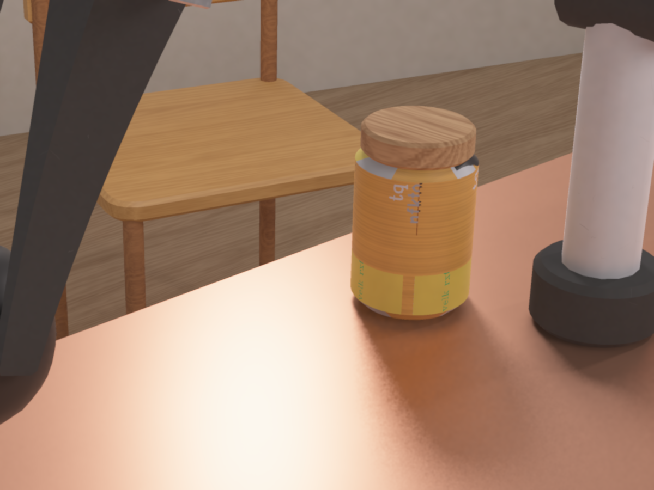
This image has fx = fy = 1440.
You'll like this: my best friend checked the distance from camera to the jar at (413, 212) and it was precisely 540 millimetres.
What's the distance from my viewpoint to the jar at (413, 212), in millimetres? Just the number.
540
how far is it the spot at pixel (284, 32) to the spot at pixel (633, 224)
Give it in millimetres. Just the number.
2138
